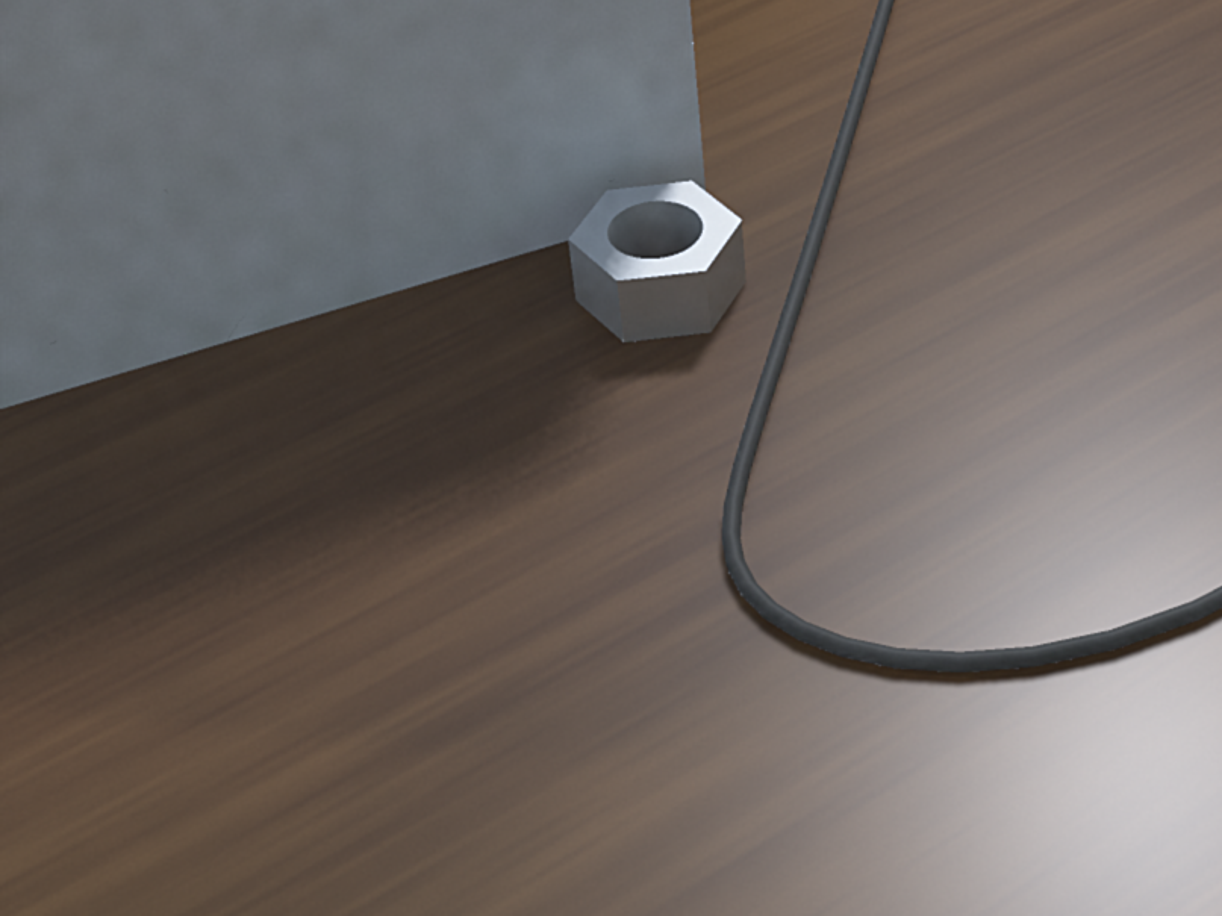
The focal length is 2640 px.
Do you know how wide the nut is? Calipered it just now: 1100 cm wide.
That 1100 cm doesn't fit this picture. I'd estimate 4 cm.

